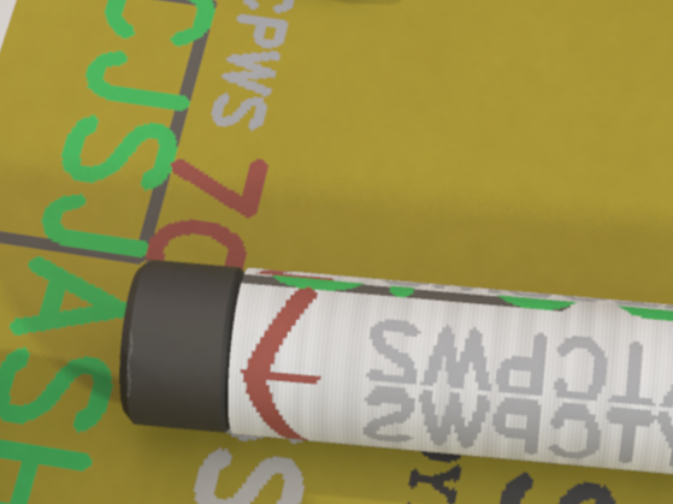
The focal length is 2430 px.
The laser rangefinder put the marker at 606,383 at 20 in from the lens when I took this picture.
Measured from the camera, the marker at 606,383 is 20 in away.
